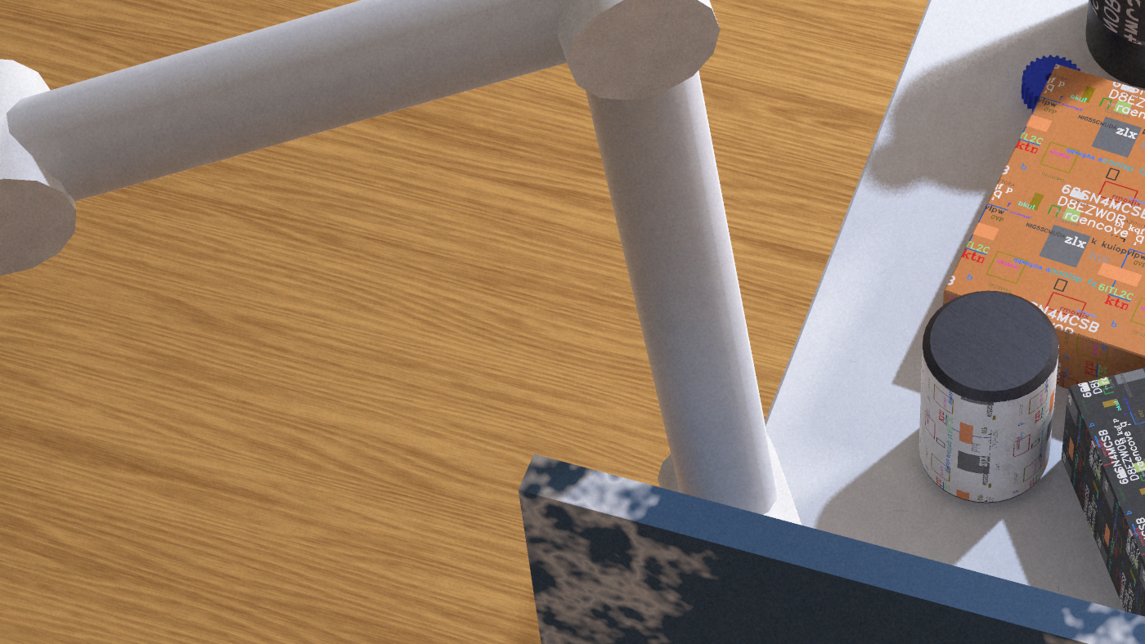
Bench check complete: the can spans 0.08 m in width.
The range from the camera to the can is 1.96 m.
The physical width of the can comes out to 0.08 m.
